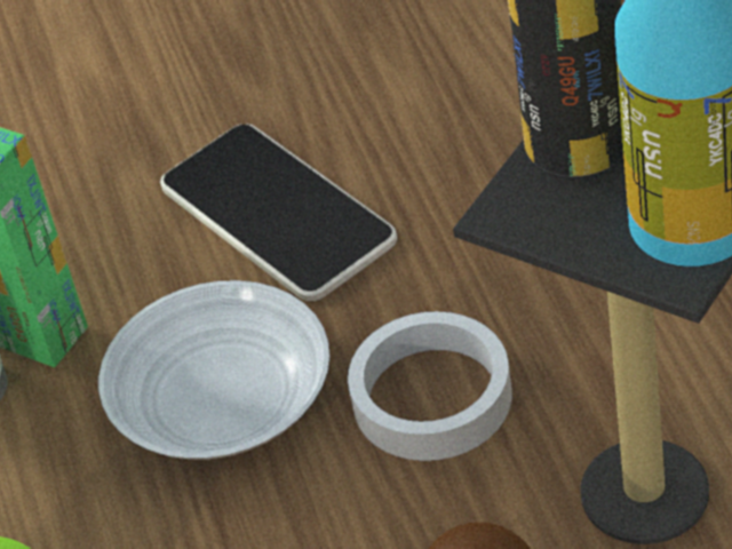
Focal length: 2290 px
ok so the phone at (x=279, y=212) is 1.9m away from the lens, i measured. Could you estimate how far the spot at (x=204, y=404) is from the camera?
1.77m.
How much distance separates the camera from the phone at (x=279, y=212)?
1.9m.
